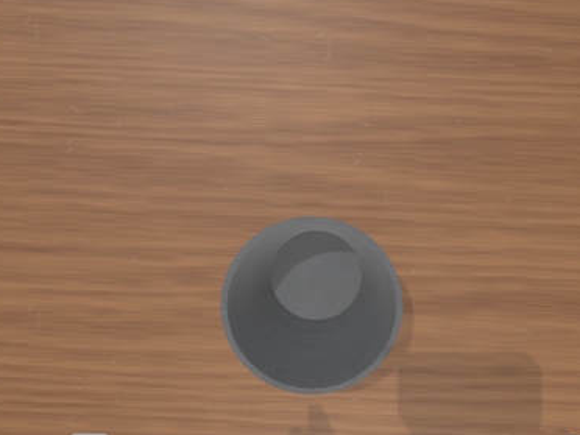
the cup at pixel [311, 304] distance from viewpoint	37.2 cm
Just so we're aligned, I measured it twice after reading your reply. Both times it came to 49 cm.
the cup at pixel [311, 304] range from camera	49 cm
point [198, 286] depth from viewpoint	50 cm
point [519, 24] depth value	46.3 cm
